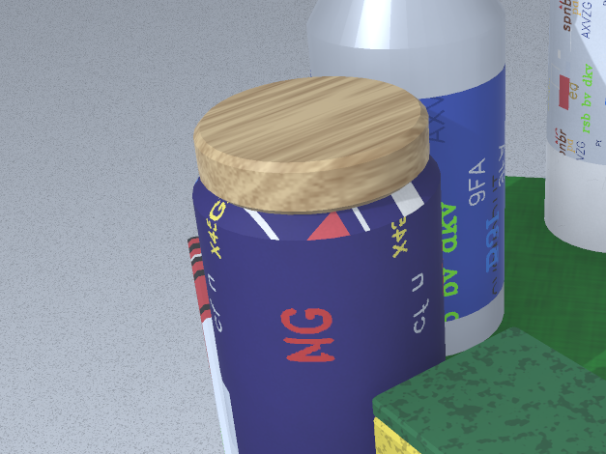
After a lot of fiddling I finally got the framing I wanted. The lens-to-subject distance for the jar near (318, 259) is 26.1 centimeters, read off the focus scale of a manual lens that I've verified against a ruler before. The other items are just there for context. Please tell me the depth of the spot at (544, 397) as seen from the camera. Approximately 27.4 centimeters.
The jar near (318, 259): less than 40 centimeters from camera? Yes.
